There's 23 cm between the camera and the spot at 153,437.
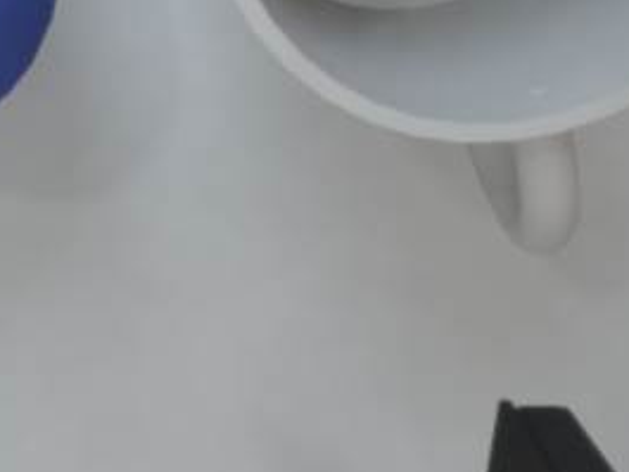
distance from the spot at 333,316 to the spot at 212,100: 6 cm.
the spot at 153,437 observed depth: 23 cm.
